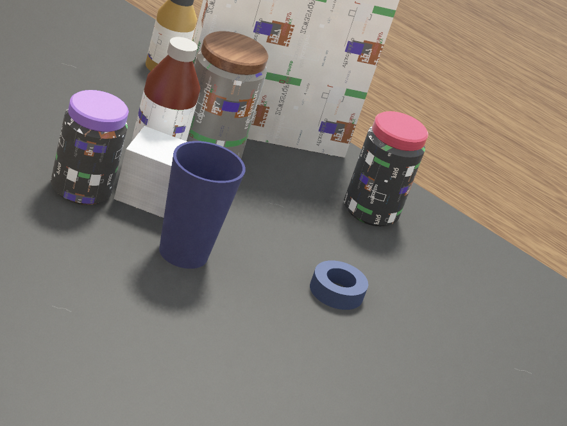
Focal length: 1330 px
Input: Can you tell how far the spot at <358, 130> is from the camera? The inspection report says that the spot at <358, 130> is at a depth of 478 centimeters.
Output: 478 centimeters.
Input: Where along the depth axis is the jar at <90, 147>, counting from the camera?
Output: About 187 centimeters.
